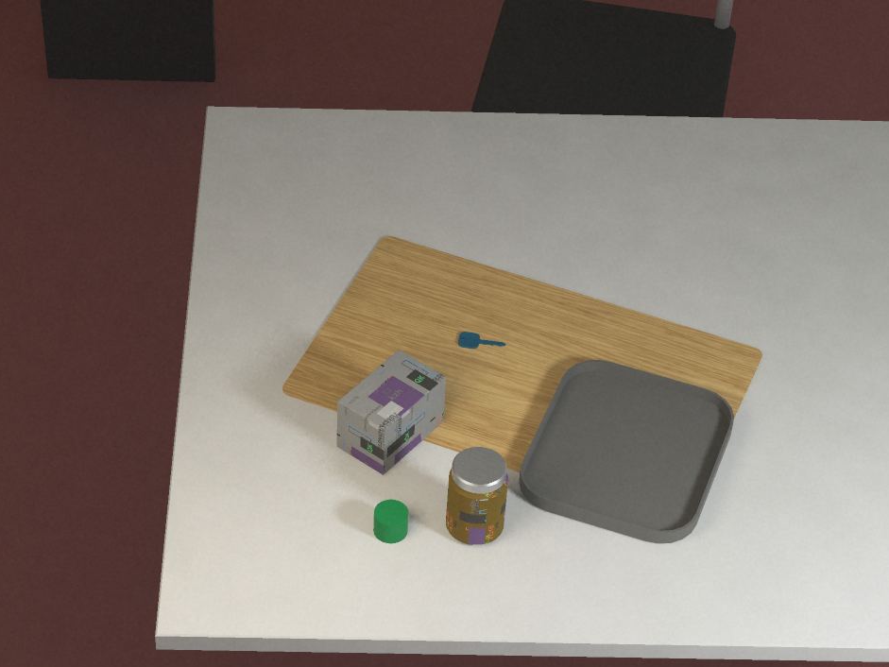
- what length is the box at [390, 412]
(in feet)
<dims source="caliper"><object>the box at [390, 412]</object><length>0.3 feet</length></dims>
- From what you told me, 0.3 feet.
